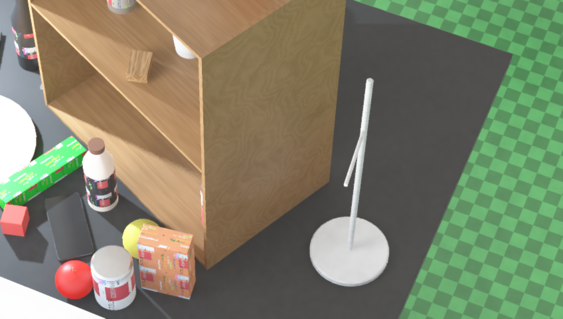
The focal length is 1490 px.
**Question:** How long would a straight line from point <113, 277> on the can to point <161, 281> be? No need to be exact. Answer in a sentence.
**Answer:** That's roughly 0.1 m.

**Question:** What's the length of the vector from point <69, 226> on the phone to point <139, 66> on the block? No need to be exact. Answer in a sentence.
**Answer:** That's roughly 0.4 m.

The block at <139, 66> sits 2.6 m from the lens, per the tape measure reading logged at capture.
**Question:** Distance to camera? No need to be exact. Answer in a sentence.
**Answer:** It's 2.6 m, as stated.

